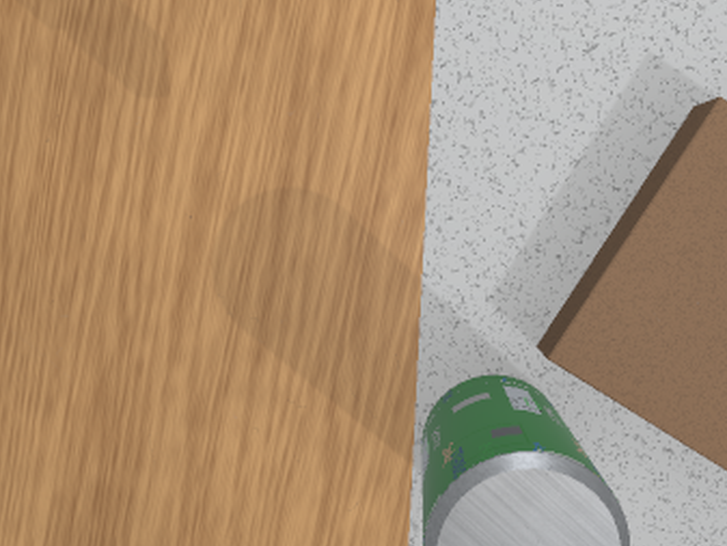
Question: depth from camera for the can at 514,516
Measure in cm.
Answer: Close to 22.7 cm.

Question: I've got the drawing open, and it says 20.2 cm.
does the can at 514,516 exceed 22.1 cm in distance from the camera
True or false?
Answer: False.

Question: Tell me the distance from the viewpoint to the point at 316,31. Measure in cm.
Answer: The camera is 30.4 cm from the point at 316,31.

